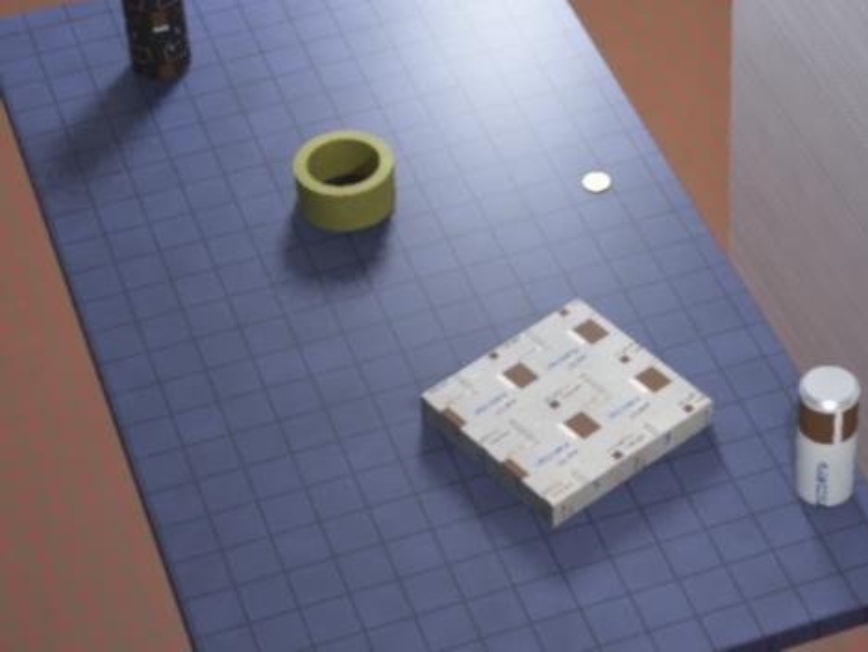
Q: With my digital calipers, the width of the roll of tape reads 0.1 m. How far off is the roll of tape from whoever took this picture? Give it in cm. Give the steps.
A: Actual size: about 10.0 cm (from the question)
Opposite edges: (297, 181), (395, 181)
Size in the image = 395 - 297 = 98 px
Focal length: about 2750 px
Depth = focal length * actual size / size in the image = 2750 * 10.0 / 98 = 280.6 cm
